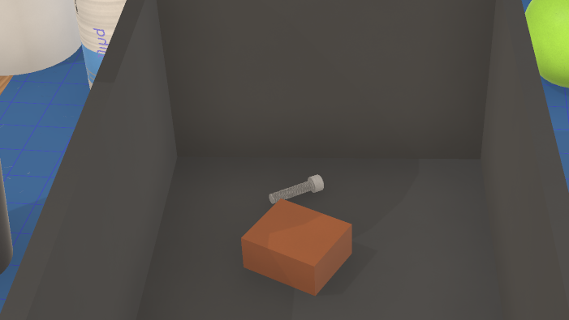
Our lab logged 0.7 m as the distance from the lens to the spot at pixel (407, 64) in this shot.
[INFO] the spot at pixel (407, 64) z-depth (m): 0.7
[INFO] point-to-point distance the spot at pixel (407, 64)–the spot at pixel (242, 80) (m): 0.116
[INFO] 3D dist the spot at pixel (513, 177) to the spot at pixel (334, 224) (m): 0.128
